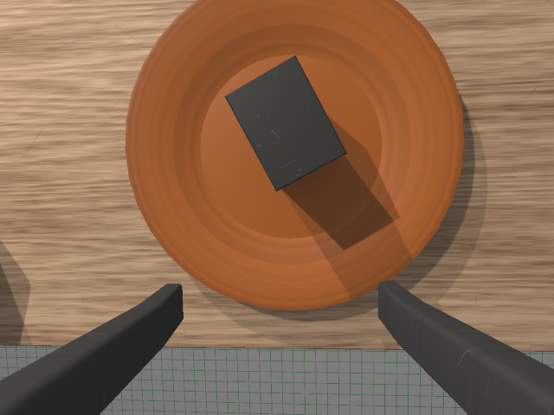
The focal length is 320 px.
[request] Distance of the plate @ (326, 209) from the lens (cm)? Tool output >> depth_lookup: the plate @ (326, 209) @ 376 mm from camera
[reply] 37.6 cm.
